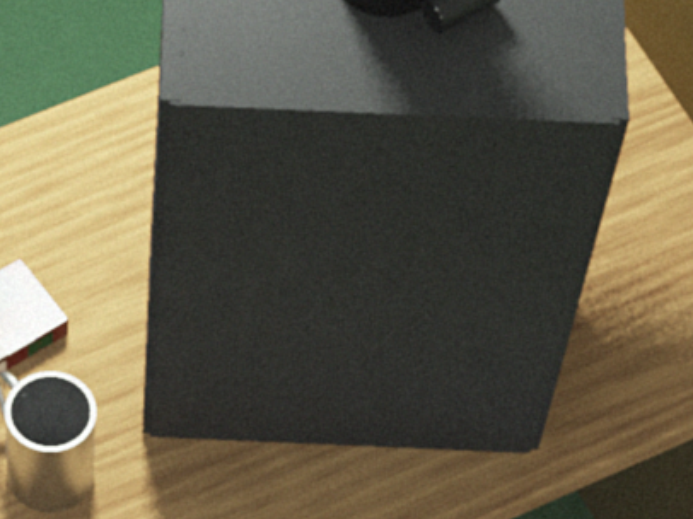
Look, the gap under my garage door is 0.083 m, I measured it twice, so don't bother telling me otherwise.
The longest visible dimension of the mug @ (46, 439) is 0.12 m.
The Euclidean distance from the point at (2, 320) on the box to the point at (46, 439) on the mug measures 0.11 m.
